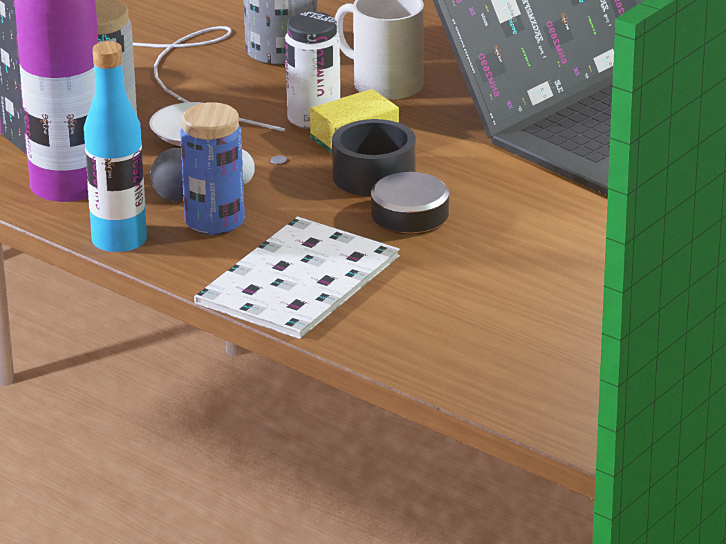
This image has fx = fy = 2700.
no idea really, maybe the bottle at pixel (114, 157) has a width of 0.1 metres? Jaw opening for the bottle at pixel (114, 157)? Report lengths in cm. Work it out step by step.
Distance ≈ 286.2 cm
Opposite edges: (85, 148), (141, 144)
Size in pixels = √((141 - 85)² + (148 - 144)²) = 56 px
True size = distance × size in pixels / focal length = 286.2 × 56 / 2700 = 5.9 cm
